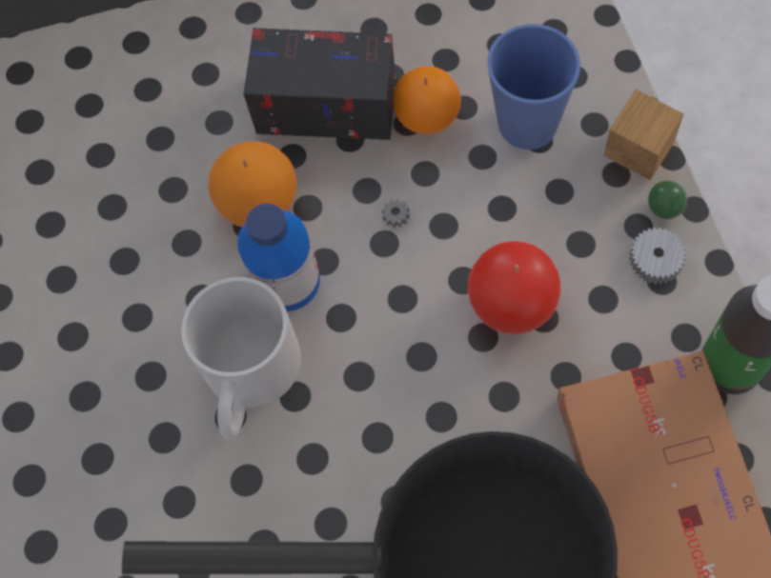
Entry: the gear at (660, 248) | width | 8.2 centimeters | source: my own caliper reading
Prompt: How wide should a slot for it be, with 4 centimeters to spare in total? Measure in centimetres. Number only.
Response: 12.2

